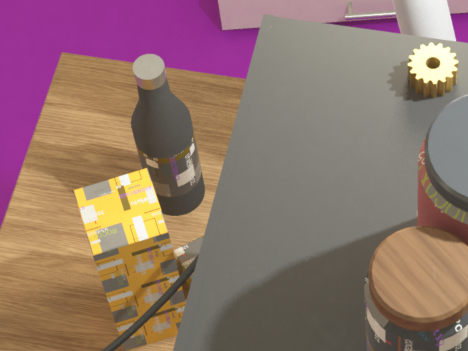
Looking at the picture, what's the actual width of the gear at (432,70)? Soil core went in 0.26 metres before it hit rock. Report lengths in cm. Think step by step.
Depth ≈ 108.2 cm
Endpoints: (407, 70), (457, 70)
Size in pixels = 457 − 407 = 50 px
Focal length ≈ 1630 px
Actual size = depth × size in pixels / focal length = 108.2 × 50 / 1630 = 3.3 cm
